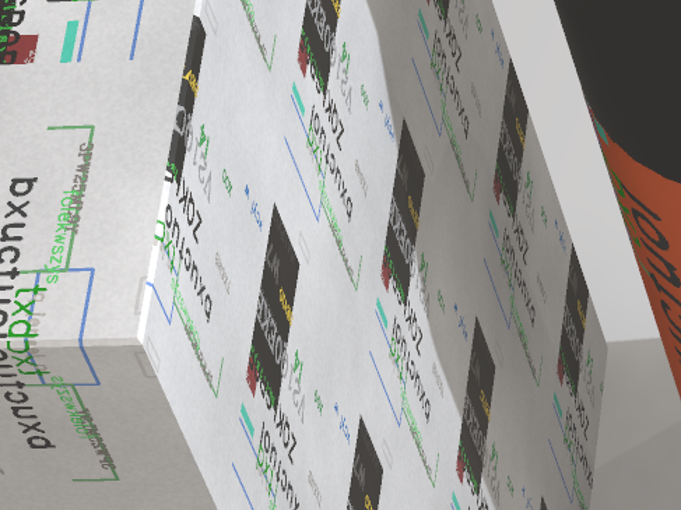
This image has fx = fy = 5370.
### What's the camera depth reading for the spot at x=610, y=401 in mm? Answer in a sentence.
The camera depth at the spot at x=610, y=401 is 1104 mm.

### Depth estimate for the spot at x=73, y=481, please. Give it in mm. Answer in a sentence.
Measured from the camera, the spot at x=73, y=481 is 825 mm away.

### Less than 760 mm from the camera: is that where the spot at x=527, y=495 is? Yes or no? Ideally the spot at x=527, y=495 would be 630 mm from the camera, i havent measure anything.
No.

